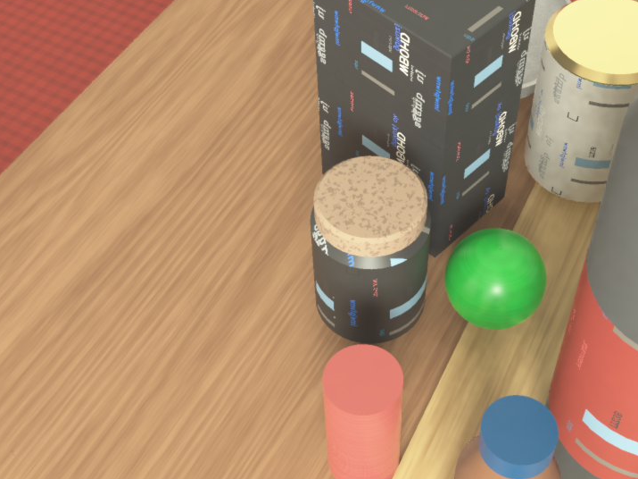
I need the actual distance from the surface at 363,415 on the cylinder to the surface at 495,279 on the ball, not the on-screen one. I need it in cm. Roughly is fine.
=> 12 centimeters
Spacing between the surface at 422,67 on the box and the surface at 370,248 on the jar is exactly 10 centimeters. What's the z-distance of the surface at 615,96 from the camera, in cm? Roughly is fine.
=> 60 centimeters
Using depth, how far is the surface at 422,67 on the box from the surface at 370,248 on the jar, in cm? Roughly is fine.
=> 10 centimeters
